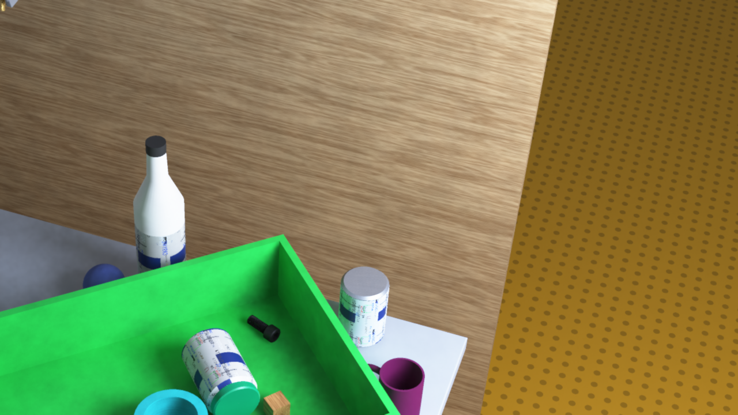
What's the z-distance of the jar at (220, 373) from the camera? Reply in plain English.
I'd say 1.85m.
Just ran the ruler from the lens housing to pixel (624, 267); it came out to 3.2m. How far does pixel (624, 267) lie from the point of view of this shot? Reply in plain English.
According to the information above, 3.2m.
